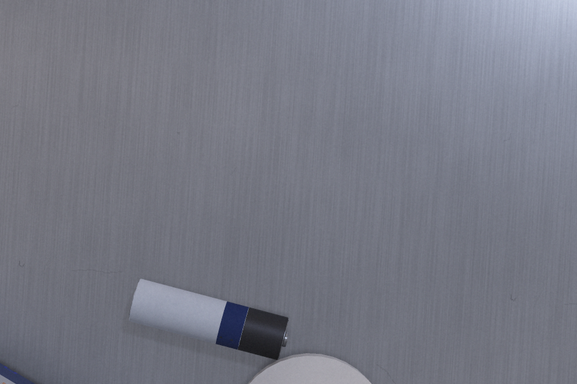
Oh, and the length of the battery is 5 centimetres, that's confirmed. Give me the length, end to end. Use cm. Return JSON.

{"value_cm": 5}

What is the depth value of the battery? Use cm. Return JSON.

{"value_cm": 48.8}

